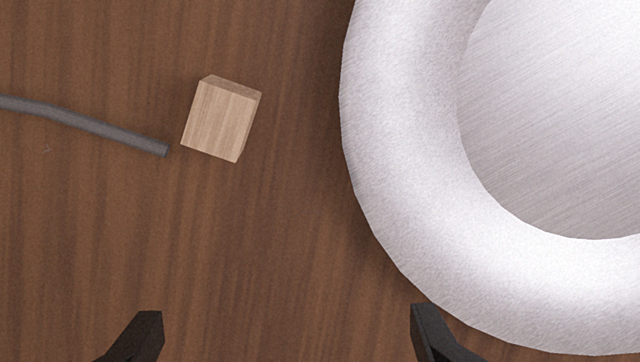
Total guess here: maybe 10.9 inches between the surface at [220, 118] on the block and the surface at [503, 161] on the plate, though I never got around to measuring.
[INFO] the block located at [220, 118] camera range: 7.8 inches
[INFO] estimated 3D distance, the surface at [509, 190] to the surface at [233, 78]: 4.6 inches
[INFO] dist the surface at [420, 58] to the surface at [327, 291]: 4 inches
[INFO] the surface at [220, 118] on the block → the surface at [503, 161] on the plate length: 4.3 inches
